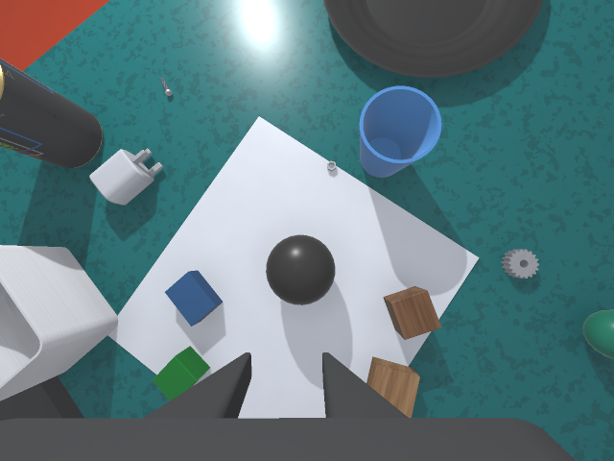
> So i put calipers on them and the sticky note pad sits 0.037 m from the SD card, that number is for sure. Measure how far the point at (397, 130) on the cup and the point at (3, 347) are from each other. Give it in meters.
0.469 m
